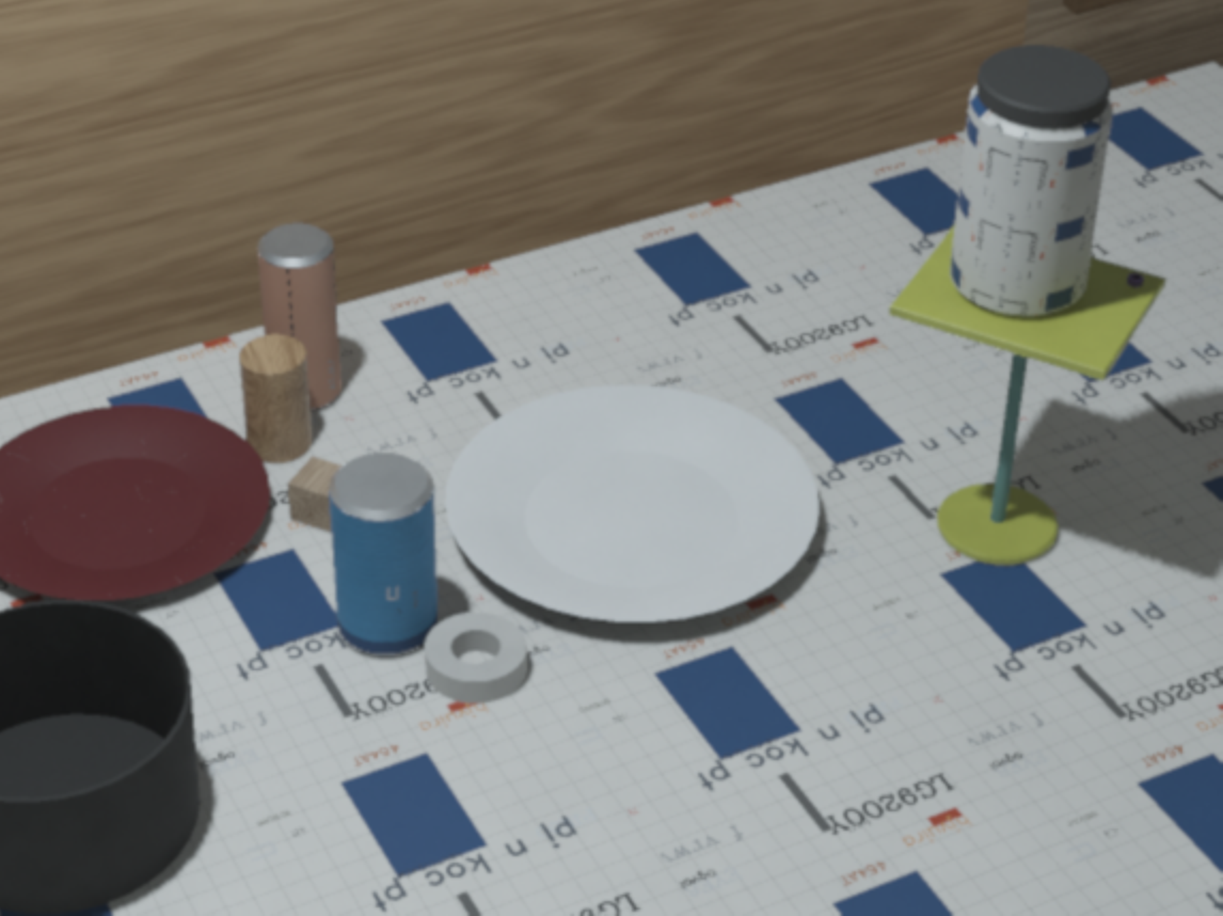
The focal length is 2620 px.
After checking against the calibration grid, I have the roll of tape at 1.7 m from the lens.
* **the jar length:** 0.17 m
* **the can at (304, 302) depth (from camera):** 1.89 m
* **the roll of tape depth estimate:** 1.7 m
